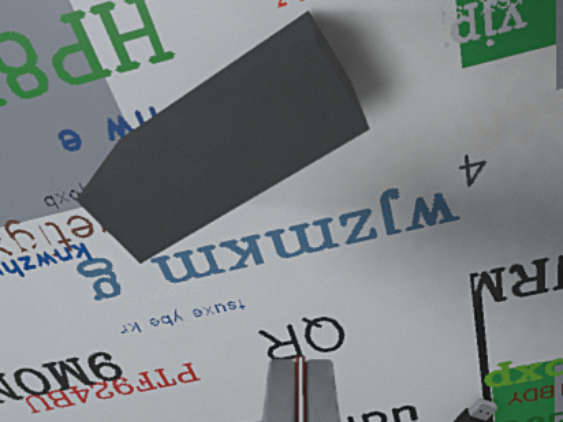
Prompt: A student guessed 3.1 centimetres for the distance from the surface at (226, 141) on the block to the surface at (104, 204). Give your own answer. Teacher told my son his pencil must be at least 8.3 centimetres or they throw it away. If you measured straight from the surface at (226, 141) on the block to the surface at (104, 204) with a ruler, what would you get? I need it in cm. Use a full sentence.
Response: Taking depth into account, the surface at (226, 141) on the block and the surface at (104, 204) are 4.9 centimetres apart.

